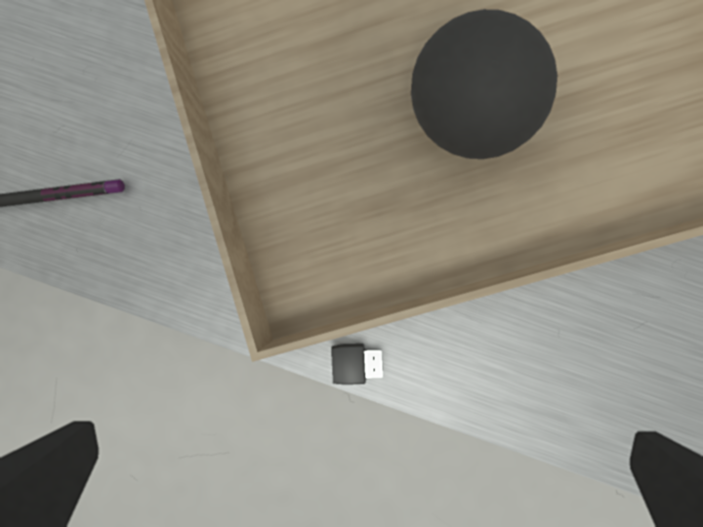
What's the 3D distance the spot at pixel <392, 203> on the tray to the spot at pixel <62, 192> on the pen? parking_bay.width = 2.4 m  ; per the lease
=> Around 0.179 m
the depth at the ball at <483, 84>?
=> Around 0.219 m
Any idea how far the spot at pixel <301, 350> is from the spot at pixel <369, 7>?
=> Around 0.184 m
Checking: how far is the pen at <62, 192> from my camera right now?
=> Around 0.297 m
